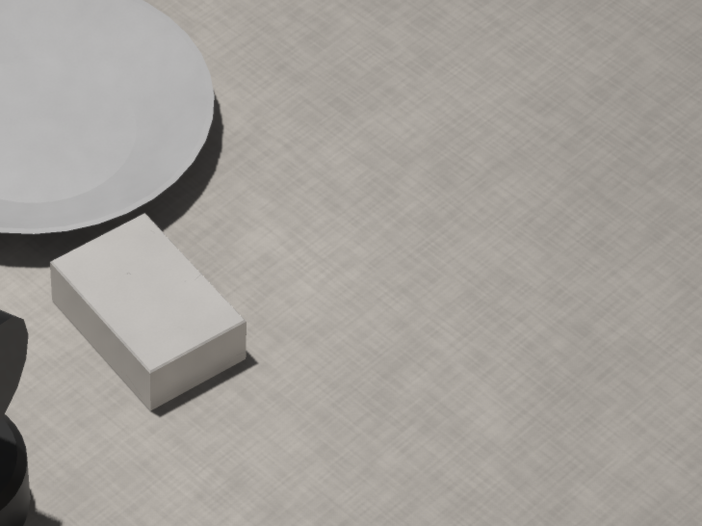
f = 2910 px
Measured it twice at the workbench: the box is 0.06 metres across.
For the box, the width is 0.06 metres.
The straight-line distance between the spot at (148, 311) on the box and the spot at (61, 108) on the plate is 0.16 metres.
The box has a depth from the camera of 1.35 metres.
